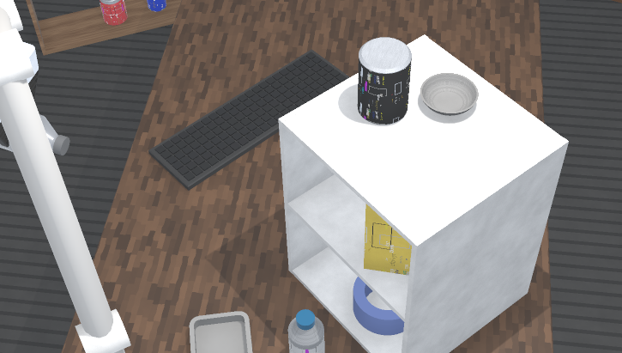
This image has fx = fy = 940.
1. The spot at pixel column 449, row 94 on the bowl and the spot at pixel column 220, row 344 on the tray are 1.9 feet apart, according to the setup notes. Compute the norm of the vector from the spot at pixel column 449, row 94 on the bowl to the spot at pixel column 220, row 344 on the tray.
1.9 feet
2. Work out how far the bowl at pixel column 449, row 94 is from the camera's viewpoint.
4.7 feet
